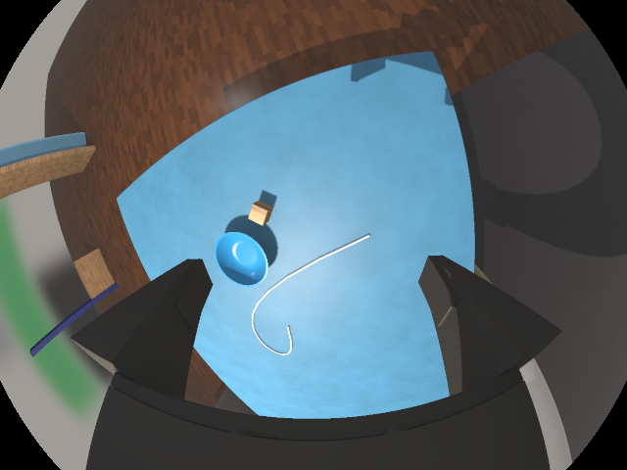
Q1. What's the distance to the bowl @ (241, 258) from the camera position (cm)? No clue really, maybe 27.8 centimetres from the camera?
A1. 32.7

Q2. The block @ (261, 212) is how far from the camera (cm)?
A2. 27.1

